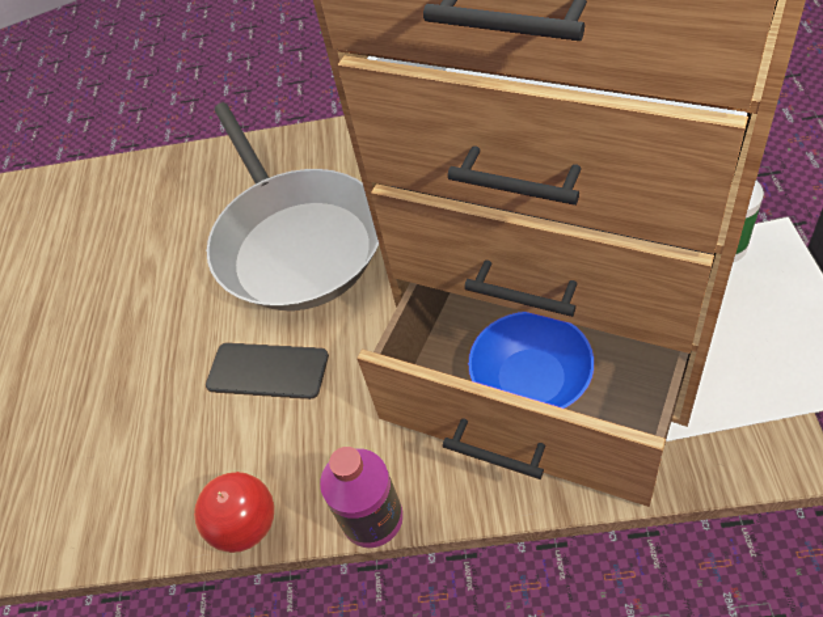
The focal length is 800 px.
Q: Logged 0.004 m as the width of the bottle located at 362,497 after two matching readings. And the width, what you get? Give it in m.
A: 0.004 m can't be right. It looks like about 0.062 m.
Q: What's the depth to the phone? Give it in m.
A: 0.974 m
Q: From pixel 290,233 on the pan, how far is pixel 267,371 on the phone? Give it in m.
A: 0.229 m
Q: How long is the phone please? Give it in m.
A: 0.142 m
